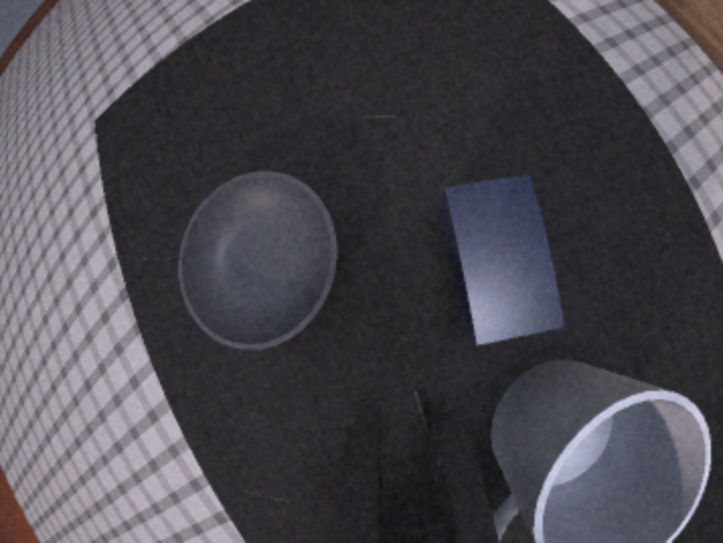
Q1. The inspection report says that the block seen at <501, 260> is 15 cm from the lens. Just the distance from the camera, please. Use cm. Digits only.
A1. 15

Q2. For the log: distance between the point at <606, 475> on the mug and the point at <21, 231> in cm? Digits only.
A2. 60.5

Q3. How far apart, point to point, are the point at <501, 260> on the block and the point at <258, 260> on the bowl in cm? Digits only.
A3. 14.5

